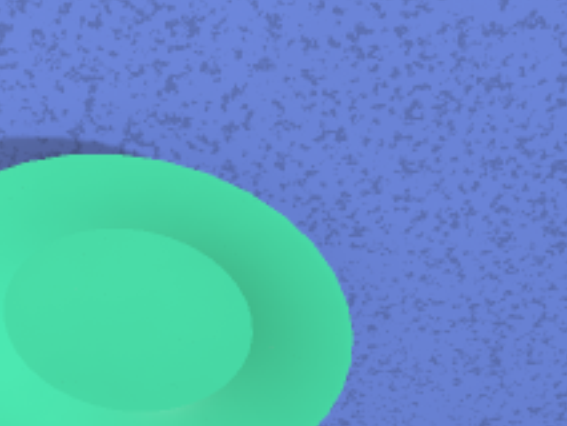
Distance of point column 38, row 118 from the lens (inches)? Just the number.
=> 9.6
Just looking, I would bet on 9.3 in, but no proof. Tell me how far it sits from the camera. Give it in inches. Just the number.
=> 9.6
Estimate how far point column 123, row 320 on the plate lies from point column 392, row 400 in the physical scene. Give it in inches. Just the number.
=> 4.7
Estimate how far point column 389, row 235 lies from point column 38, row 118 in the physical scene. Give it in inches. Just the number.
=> 5.1
